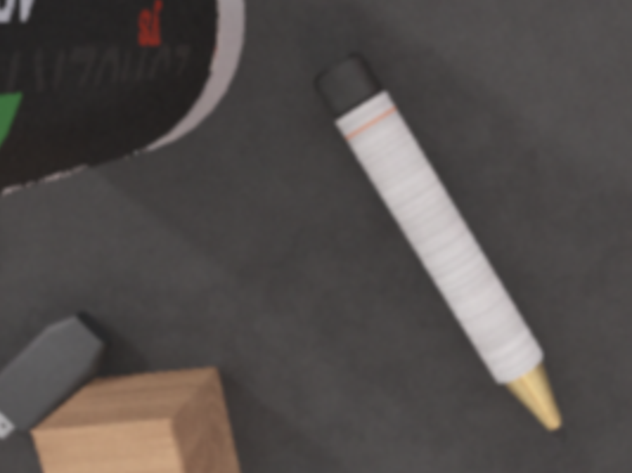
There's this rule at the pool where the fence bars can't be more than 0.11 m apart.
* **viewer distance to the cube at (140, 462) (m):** 0.182
